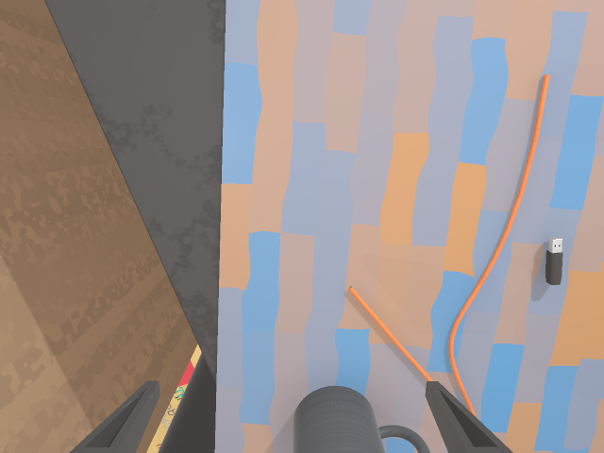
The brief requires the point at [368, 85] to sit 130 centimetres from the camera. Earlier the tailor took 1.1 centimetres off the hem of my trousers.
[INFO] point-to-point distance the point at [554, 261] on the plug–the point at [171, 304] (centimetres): 75.2
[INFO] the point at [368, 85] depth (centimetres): 33.8
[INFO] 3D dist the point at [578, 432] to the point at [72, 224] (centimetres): 70.4
